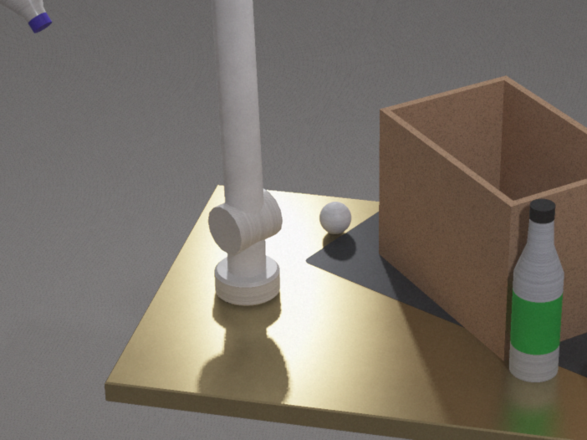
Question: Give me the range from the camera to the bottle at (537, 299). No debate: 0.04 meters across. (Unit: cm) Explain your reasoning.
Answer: Real span = 4.0 cm (your figure)
Opposite edges: (512, 288), (562, 291)
Apparent span = √((562 − 512)² + (291 − 288)²) = 50 px
Focal length ≈ 1810 px
Depth = focal length × real span ÷ apparent span = 1810 × 4.0 ÷ 50 = 144.8 cm
